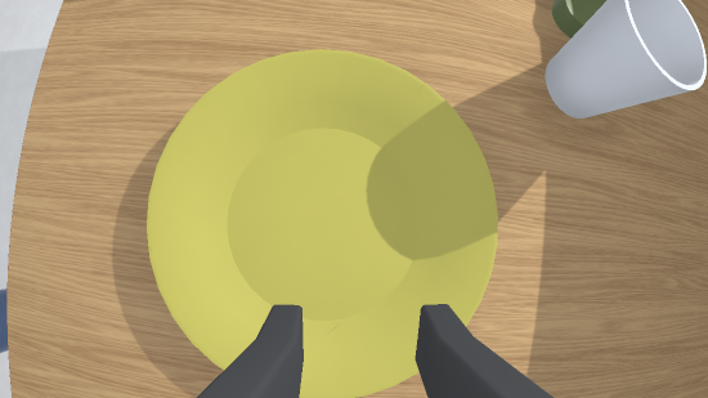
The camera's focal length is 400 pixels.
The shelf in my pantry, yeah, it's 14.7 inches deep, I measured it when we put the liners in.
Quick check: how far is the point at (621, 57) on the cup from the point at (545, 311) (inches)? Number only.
6.8
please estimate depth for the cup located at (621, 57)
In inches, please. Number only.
7.2
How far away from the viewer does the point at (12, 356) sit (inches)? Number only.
8
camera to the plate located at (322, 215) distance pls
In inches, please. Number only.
9.3
